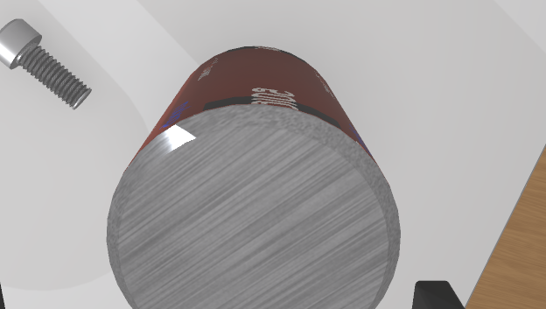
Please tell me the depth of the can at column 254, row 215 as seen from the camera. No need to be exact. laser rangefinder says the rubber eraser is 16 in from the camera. 5 in.
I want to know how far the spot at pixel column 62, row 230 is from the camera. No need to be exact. 10 in.
